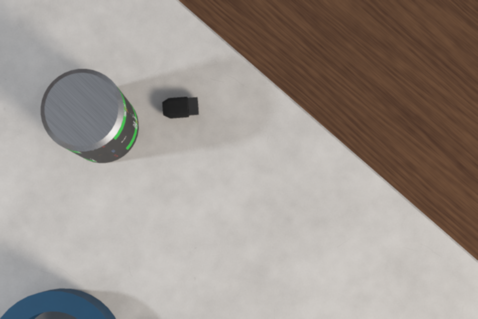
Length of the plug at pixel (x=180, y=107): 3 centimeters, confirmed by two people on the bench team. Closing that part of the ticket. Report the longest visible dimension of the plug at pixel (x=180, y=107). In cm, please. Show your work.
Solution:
True size = 3.0 cm (as stated)
No estimate is needed, so the answer is 3.0 cm.
